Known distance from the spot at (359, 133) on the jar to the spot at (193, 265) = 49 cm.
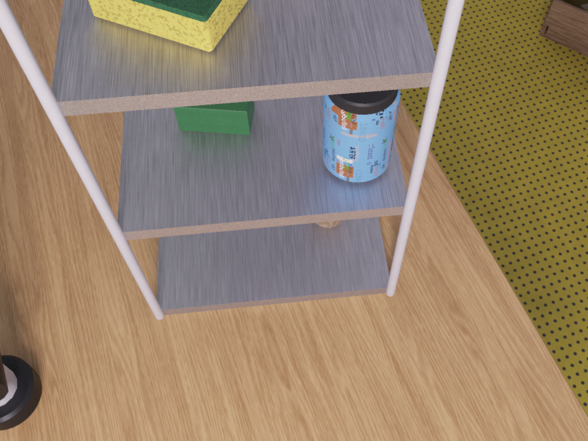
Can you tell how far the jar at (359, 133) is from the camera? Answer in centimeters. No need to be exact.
87 cm
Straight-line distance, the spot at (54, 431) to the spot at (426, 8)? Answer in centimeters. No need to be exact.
264 cm
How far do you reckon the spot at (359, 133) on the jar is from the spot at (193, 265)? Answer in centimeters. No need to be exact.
49 cm
